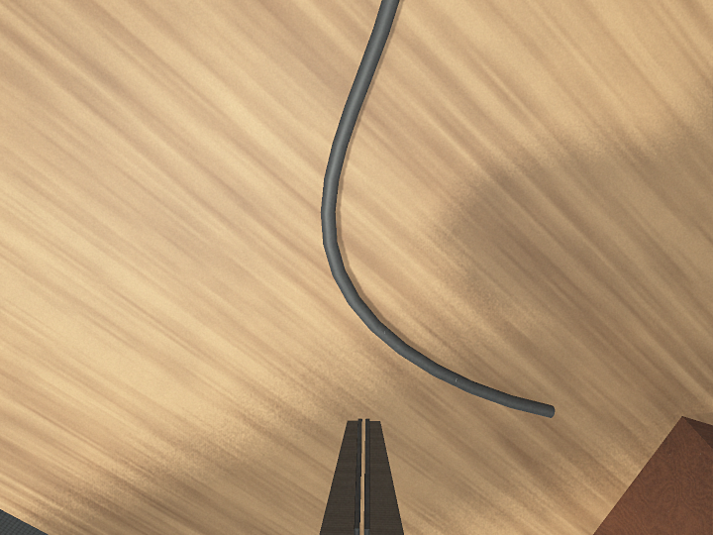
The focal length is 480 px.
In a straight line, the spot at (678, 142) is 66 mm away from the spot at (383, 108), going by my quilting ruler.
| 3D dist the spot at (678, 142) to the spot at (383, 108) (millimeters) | 66 |
